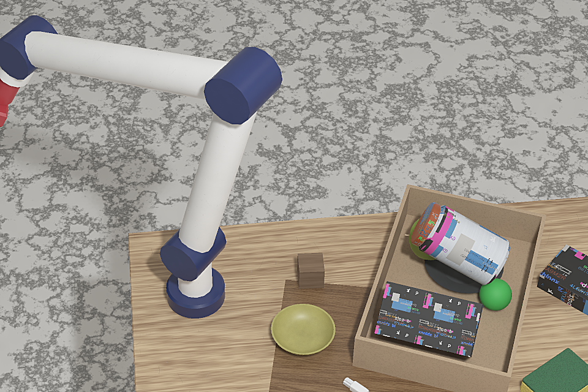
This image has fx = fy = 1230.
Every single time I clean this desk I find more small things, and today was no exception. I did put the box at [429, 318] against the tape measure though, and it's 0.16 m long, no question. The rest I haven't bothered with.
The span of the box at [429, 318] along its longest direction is 0.16 m.
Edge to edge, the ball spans 0.05 m.
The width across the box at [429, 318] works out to 0.09 m.
